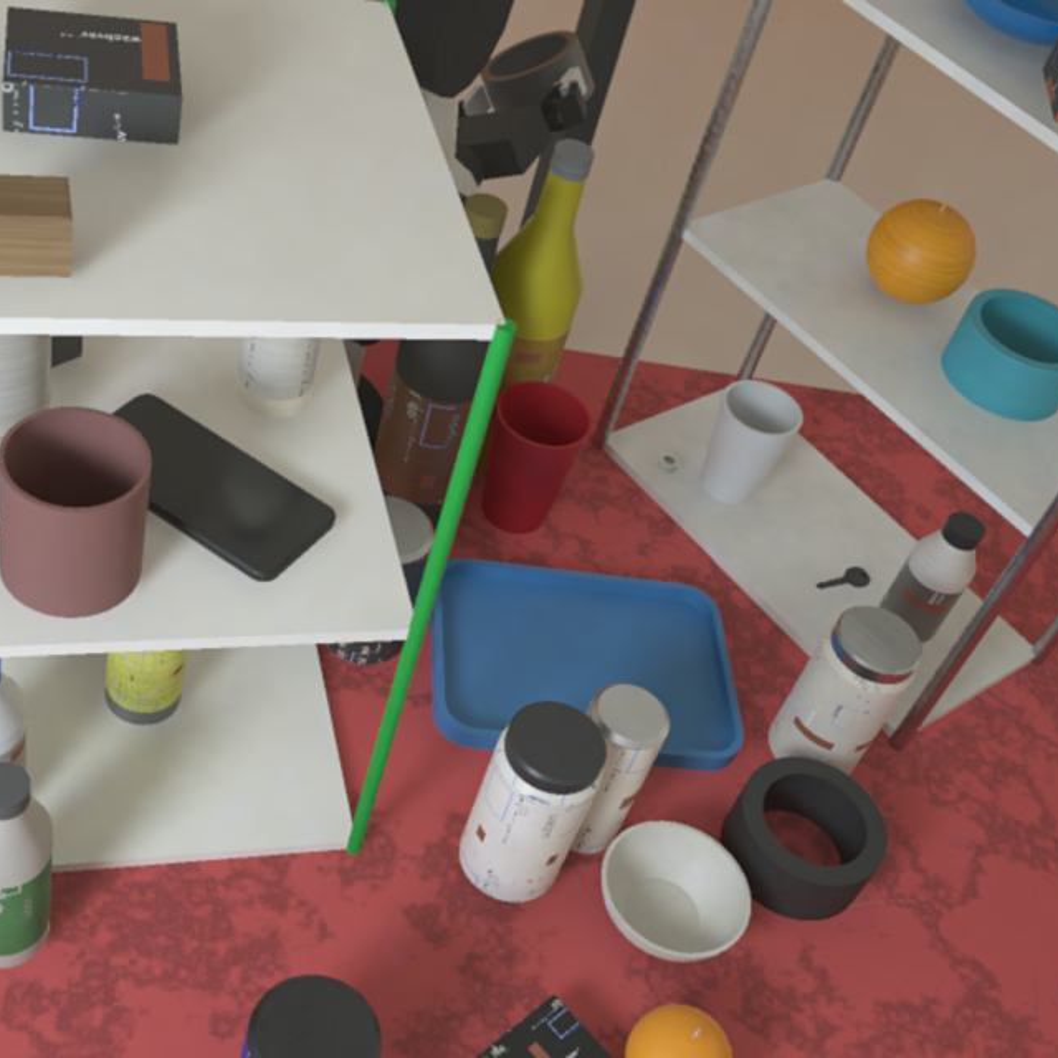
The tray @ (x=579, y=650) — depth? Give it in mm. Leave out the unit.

1216

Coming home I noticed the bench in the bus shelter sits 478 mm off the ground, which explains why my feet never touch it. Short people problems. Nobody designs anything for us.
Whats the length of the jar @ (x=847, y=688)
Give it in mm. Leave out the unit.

124

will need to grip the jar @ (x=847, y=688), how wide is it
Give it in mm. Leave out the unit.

66

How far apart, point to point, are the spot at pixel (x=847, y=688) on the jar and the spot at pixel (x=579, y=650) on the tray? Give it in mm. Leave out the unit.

215

